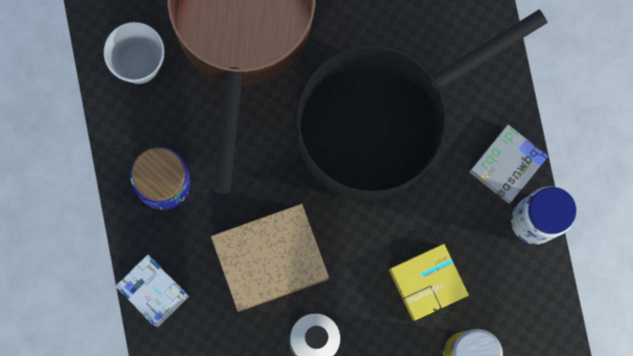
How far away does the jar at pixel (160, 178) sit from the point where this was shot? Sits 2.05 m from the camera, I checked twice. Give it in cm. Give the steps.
Distance from the camera ≈ 205.0 cm (as stated)
No estimate is needed, so the answer is 205.0 cm.
